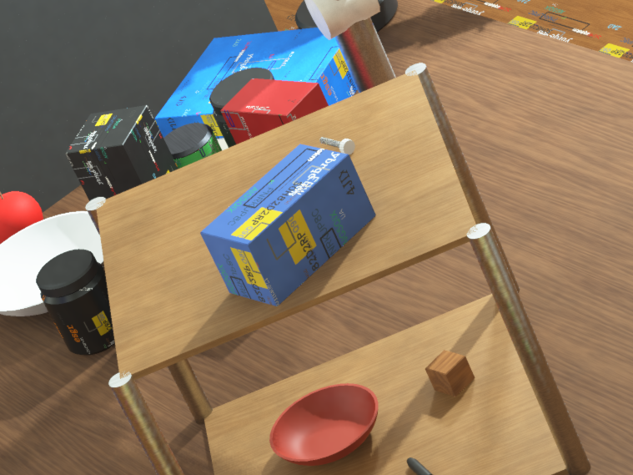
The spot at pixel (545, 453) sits 2.45 metres from the camera.
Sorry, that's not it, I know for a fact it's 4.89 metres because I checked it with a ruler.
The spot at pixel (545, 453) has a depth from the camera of 4.89 metres.
